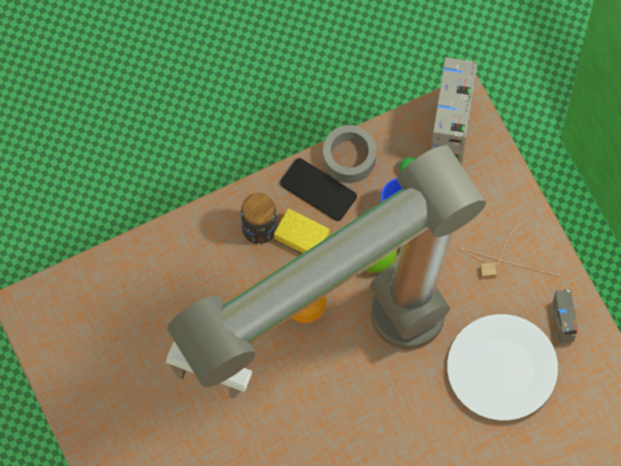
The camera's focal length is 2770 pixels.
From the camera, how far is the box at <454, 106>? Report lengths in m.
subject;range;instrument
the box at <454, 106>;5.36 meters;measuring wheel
It's 5.36 meters away.
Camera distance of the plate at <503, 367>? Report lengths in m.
That's 5.39 meters.
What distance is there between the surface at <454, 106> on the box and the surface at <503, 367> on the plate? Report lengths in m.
It comes to 0.52 meters.
